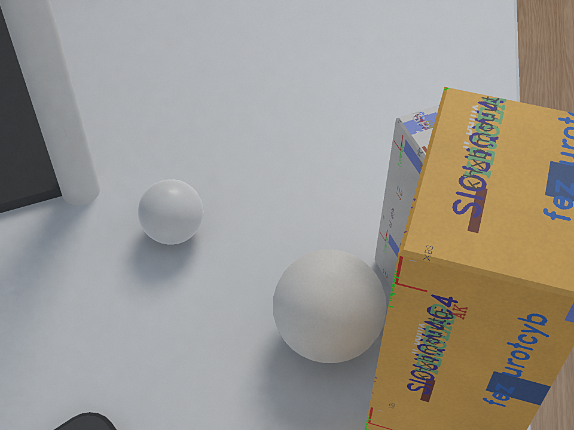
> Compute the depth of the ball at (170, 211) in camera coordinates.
34.7 cm
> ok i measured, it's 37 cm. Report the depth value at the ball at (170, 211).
37 cm
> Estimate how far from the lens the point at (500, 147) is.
18.5 cm
